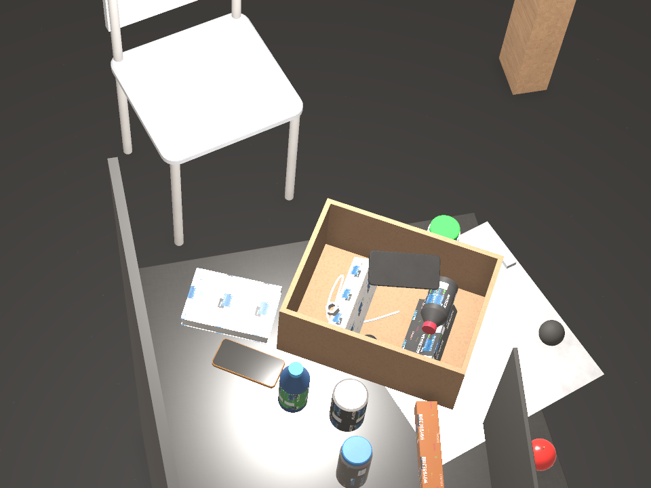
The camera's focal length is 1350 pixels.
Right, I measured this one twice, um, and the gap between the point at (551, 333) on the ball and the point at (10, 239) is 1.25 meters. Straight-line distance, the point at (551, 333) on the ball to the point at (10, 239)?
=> 1.25 meters
